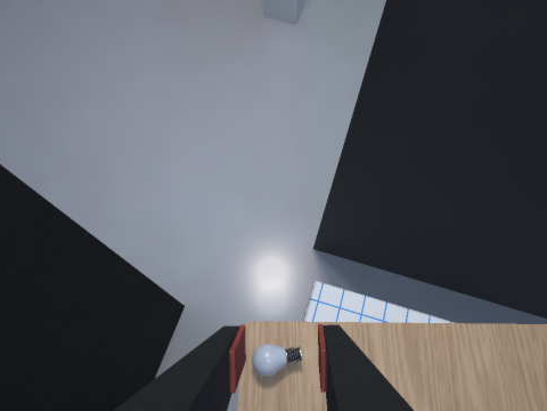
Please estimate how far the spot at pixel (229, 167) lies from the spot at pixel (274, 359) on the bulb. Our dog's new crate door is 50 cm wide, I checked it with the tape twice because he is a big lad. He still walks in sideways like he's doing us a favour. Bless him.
105 cm
